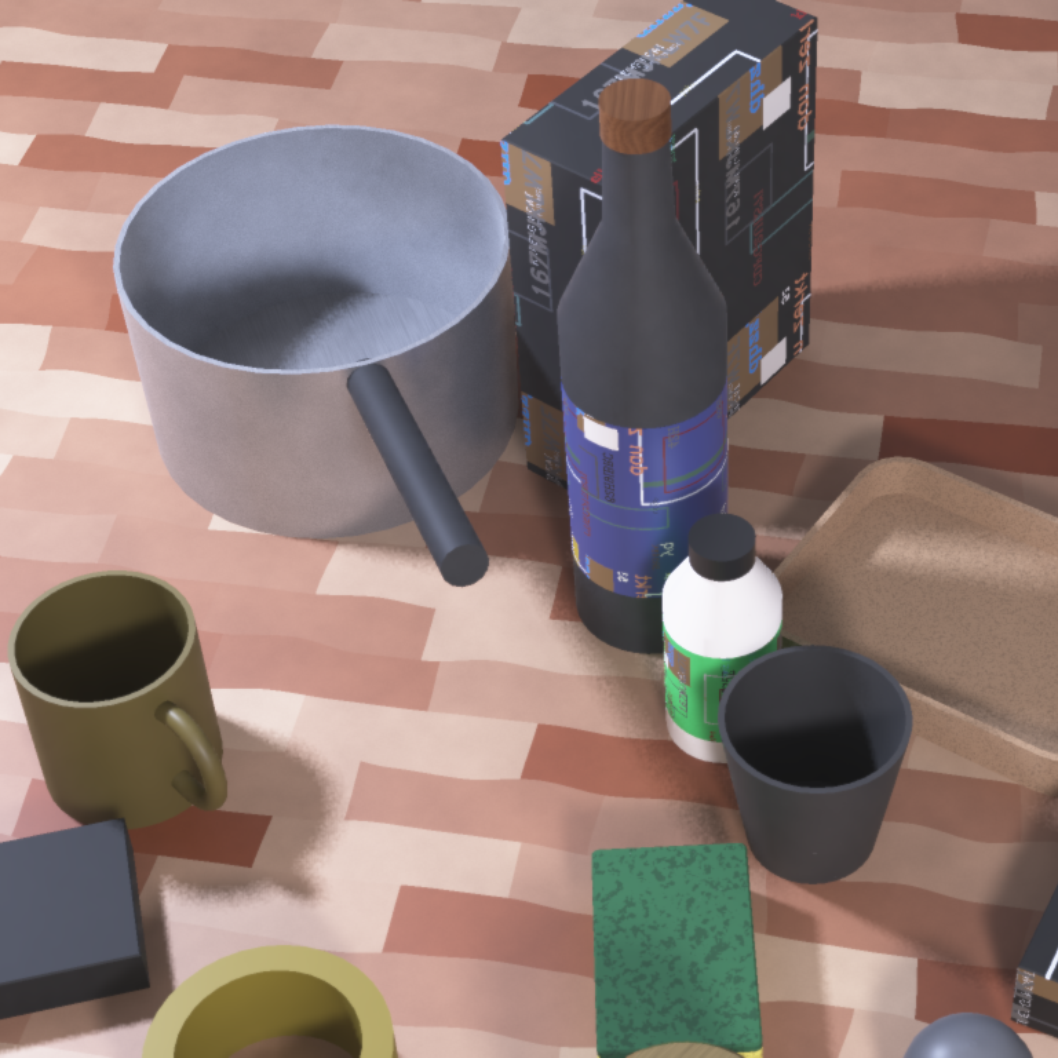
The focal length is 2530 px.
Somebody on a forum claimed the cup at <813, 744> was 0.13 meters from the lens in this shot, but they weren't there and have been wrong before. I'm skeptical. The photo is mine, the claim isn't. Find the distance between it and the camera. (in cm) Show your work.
Actual size ≈ 7.8 cm
Edge pixels: (720, 733), (891, 789)
Size in the image = √((891 - 720)² + (789 - 733)²) = 180 px
Depth = focal length · actual size / size in the image = 2530 · 7.8 / 180 = 109.6 cm
